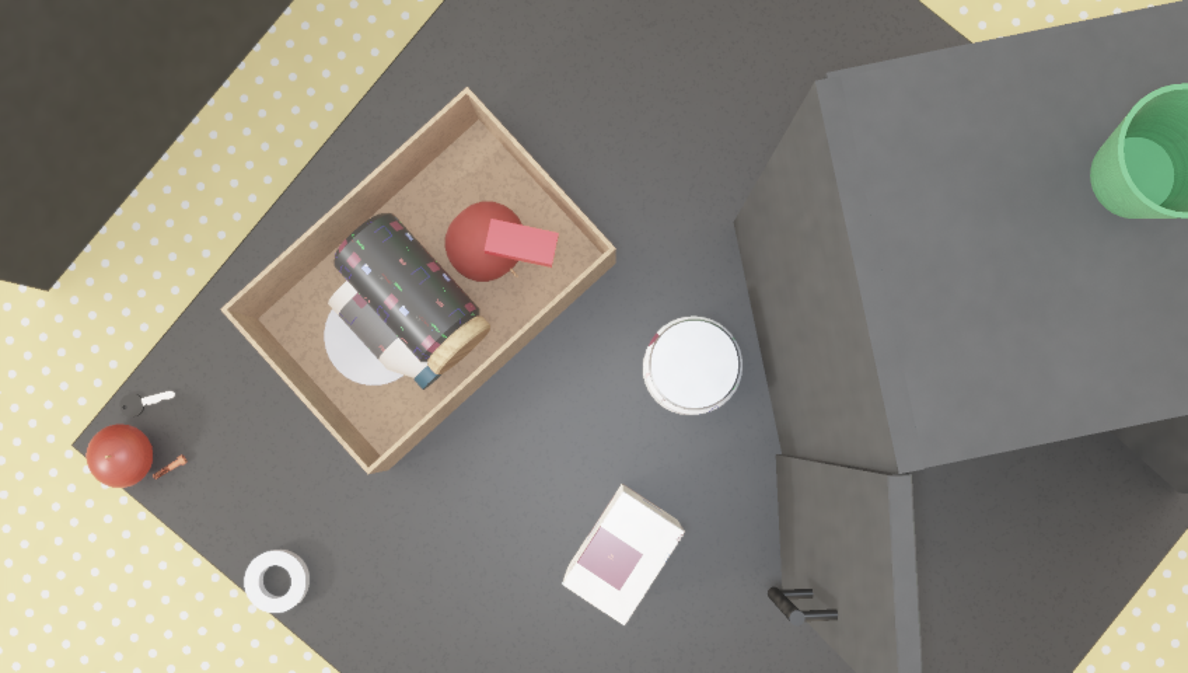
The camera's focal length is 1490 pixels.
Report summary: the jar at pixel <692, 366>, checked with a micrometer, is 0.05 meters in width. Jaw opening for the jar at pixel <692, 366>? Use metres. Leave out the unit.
0.05
